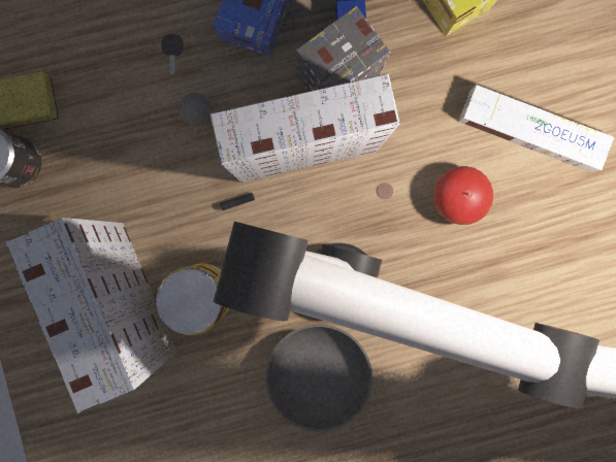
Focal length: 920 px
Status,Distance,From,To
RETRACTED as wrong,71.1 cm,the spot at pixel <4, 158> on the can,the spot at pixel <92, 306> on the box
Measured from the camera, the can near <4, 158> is 105.5 cm away.
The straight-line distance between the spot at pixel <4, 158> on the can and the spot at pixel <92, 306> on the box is 27.4 cm.
